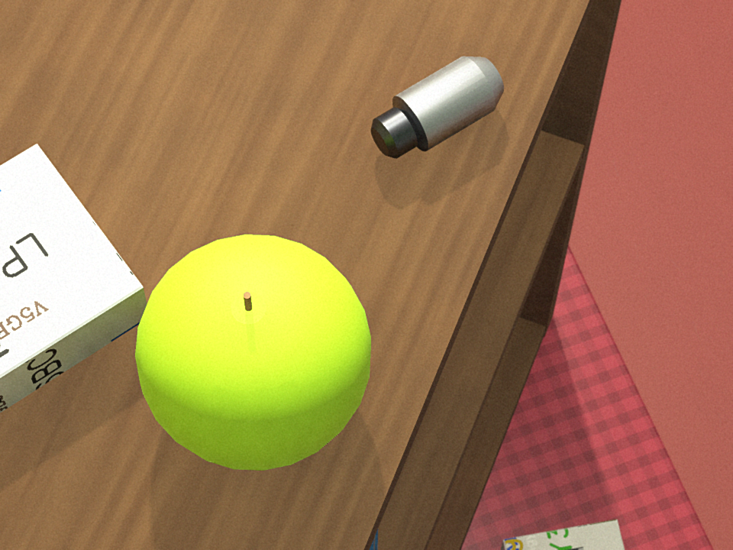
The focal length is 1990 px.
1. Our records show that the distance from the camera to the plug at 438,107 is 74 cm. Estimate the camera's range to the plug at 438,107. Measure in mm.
740 mm
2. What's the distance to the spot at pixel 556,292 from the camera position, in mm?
1207 mm
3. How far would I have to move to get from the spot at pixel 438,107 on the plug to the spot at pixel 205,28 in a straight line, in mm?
105 mm
